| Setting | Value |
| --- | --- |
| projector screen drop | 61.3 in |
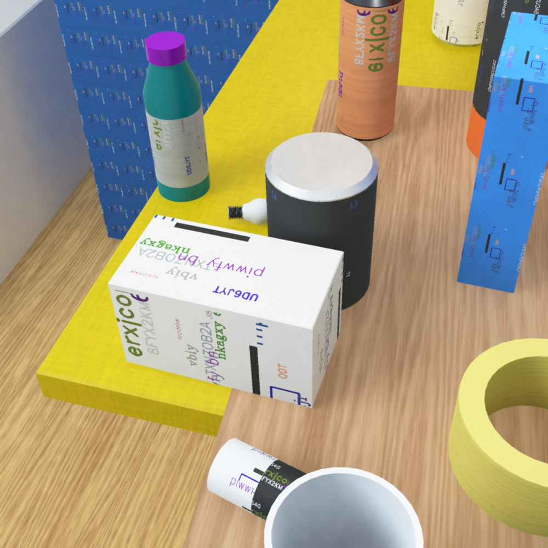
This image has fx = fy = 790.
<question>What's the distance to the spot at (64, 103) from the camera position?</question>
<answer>~78.1 in</answer>
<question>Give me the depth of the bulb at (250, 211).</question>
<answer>~24.6 in</answer>
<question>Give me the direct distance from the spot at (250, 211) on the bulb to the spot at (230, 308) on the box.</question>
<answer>~6.9 in</answer>
